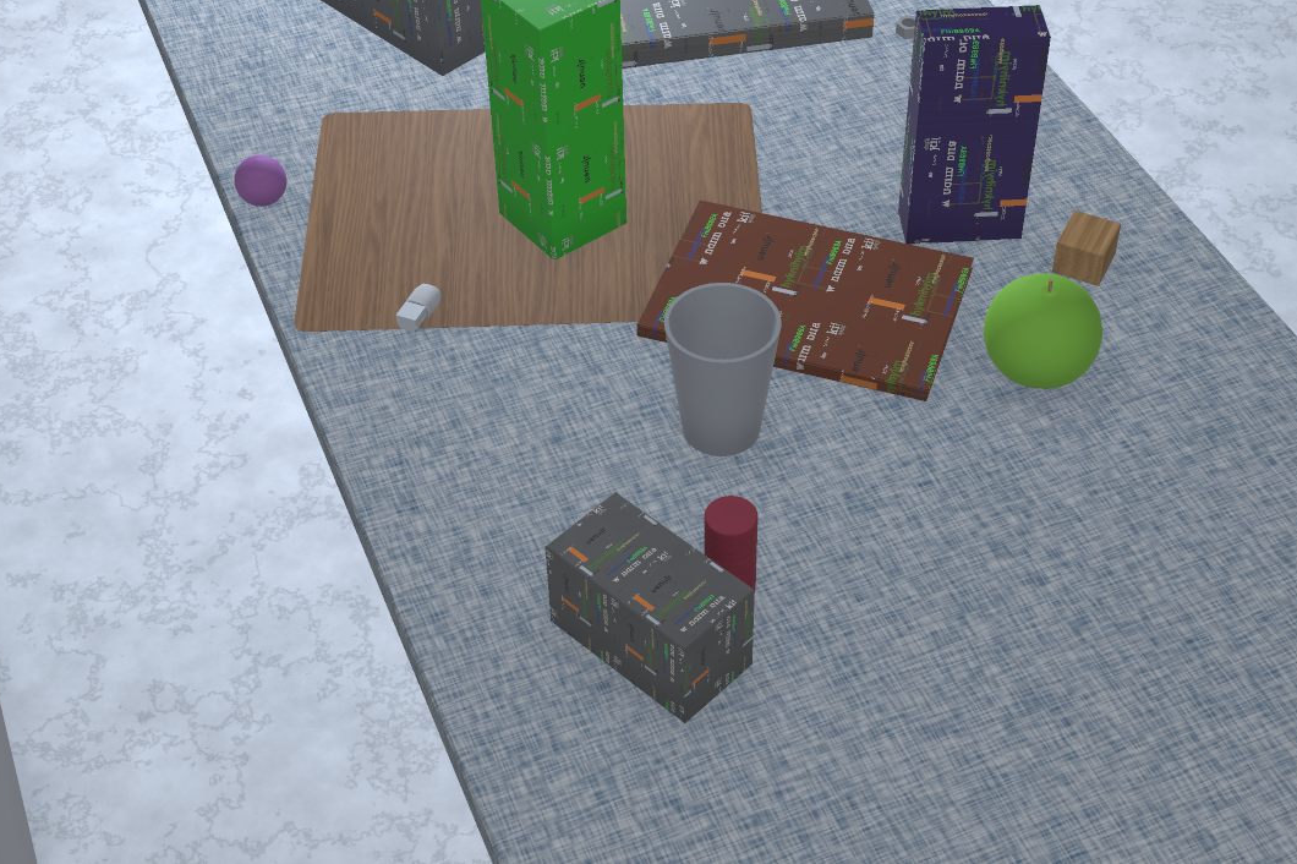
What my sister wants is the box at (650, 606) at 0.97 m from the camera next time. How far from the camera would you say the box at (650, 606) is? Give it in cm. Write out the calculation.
Physical size ≈ 9.2 cm
Endpoints: (606, 661), (692, 547)
Apparent size = √((692 − 606)² + (661 − 547)²) = 143 px
Focal length ≈ 2070 px
Distance from the camera = focal length × physical size / apparent size = 2070 × 9.2 / 143 = 133.2 cm
